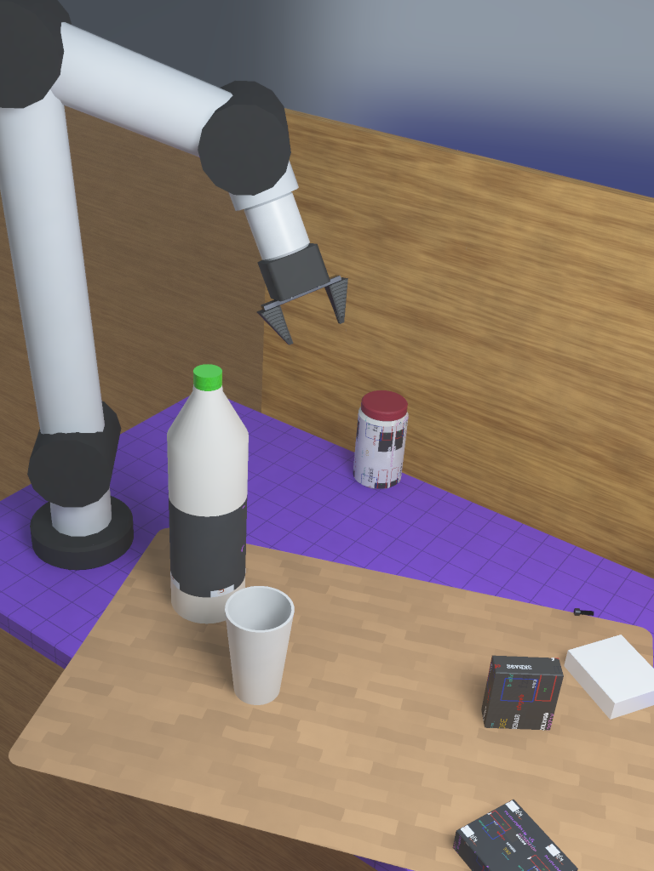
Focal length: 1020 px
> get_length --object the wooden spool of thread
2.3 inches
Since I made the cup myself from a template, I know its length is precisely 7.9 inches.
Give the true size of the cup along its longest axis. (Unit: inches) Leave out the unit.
7.9
